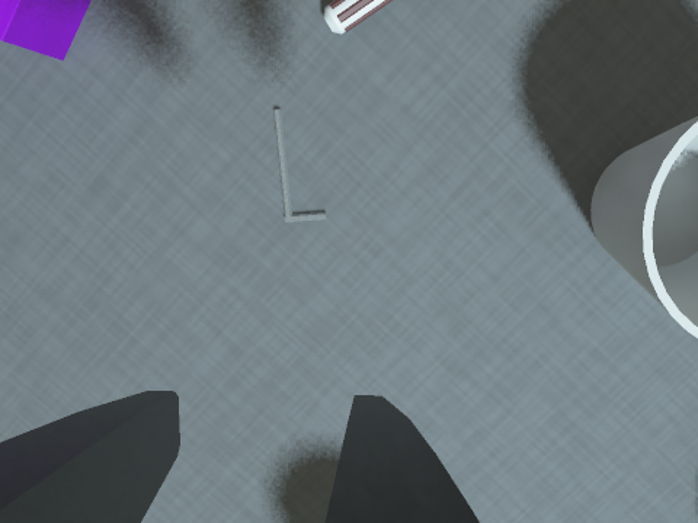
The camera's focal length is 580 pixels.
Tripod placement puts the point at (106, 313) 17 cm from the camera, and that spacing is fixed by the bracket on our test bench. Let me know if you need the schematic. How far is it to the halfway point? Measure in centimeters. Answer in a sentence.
Going by the figure you gave, it's 8.5 cm.
